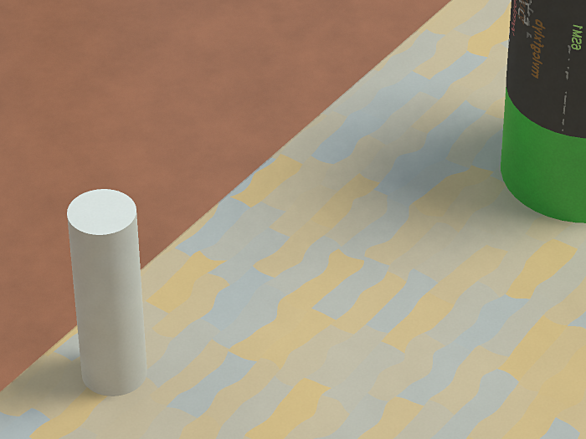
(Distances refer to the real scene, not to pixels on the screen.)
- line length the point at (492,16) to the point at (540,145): 123 mm.
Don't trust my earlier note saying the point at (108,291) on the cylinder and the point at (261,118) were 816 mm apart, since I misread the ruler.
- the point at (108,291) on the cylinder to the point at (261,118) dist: 1525 mm.
